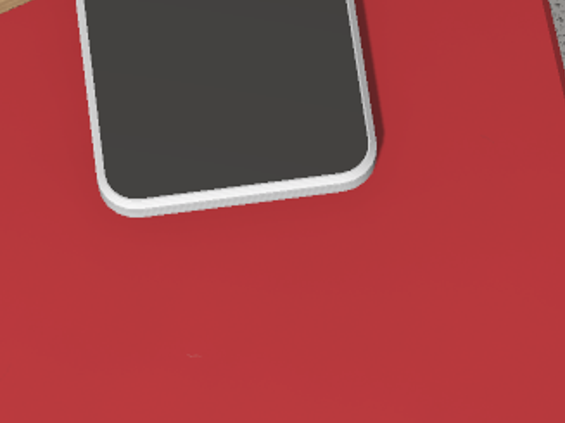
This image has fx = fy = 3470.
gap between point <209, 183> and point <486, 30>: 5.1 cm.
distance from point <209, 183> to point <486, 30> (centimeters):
5.1
